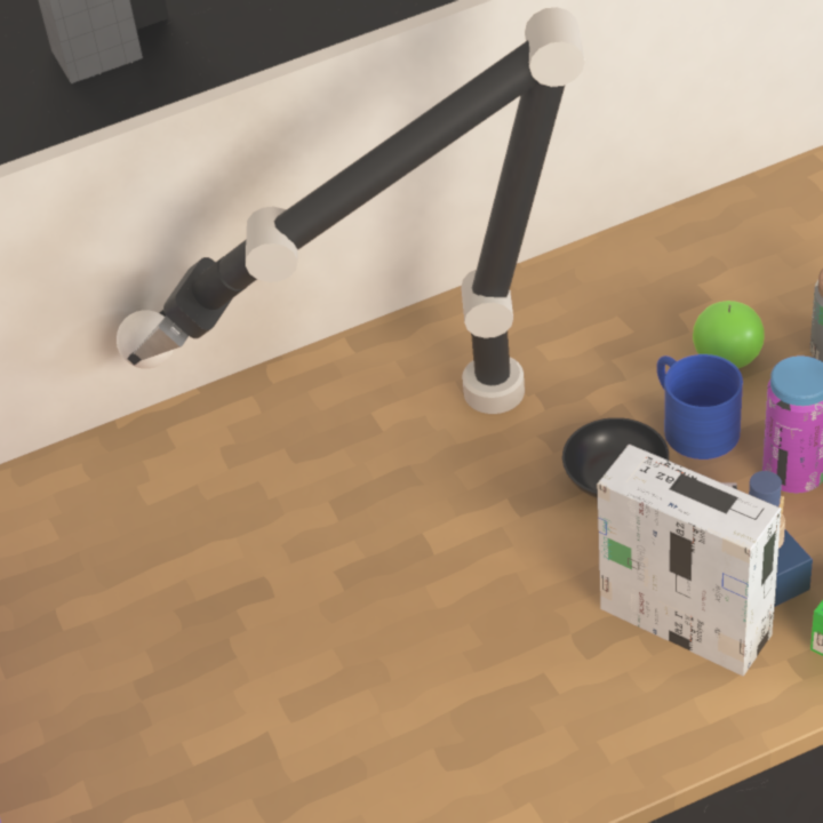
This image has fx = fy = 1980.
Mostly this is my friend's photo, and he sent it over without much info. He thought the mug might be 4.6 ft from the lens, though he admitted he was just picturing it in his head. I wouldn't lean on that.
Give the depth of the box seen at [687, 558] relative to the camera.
6.3 ft.

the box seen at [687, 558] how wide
0.6 ft.

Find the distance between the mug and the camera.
7.4 ft.

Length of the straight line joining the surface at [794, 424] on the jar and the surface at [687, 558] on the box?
0.8 ft.

